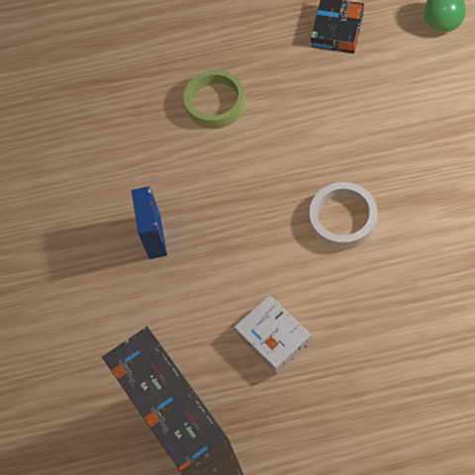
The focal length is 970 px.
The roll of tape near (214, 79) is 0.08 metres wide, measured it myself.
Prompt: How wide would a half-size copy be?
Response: 0.04 metres

